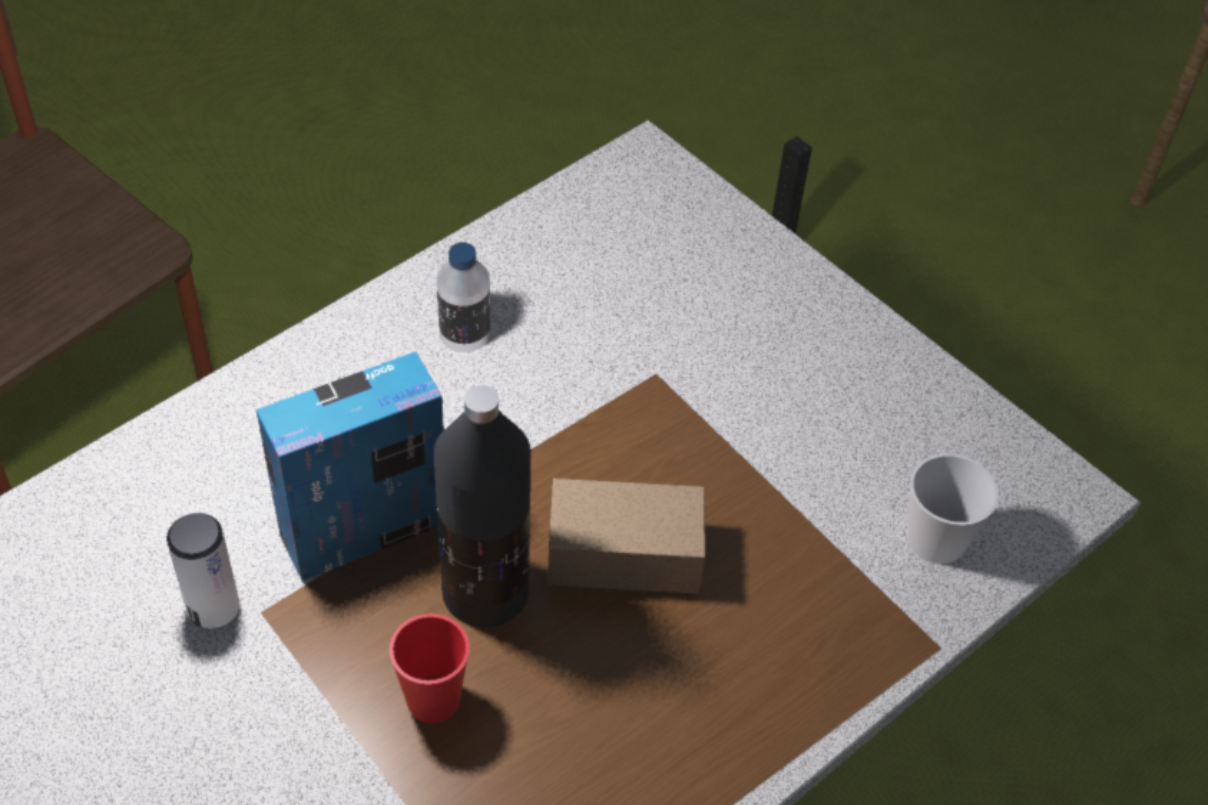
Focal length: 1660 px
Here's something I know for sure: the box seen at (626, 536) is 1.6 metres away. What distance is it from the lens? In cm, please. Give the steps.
Distance = 160.0 cm (your figure)
No estimate is needed, so the answer is 160.0 cm.
